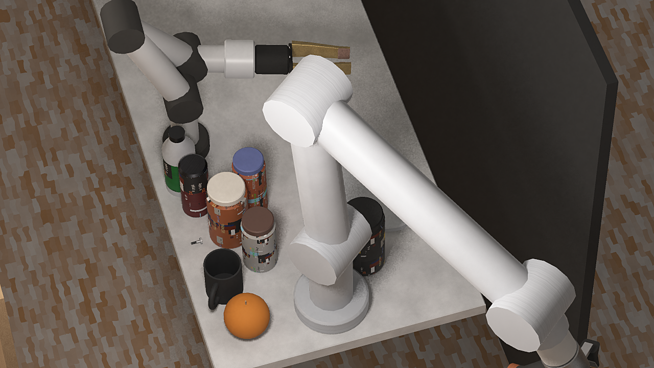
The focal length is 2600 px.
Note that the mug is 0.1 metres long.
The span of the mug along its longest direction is 0.1 metres.
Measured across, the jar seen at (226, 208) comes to 0.07 metres.
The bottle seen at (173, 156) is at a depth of 4.66 metres.
